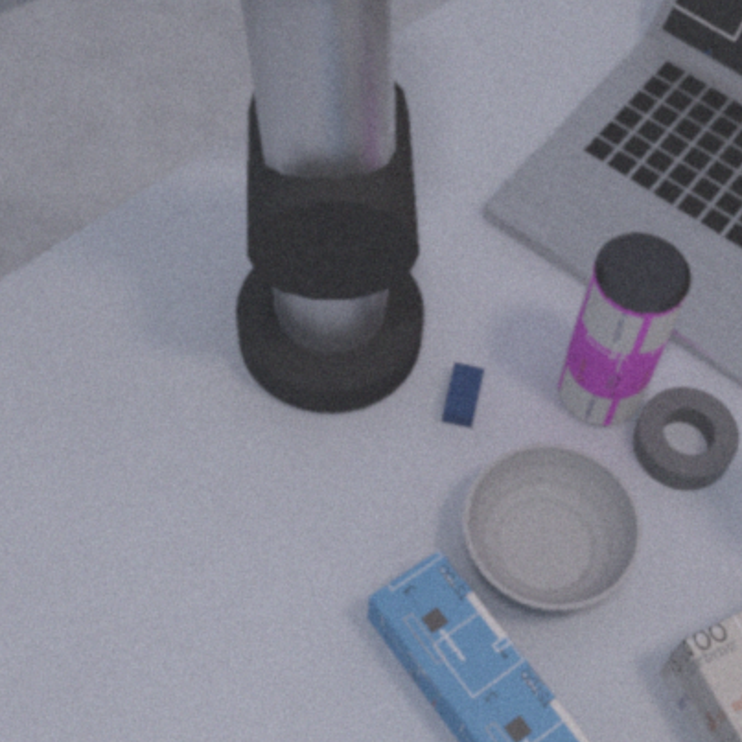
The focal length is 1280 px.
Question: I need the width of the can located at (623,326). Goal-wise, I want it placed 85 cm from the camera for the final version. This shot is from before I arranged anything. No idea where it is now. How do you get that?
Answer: Depth ~ 70.3 cm
Edges: (580, 311), (663, 347)
Span in the image = sqrt((663 - 580)**2 + (347 - 311)**2) = 90 px
Actual span = depth * span in the image / focal length = 70.3 * 90 / 1280 = 4.9 cm
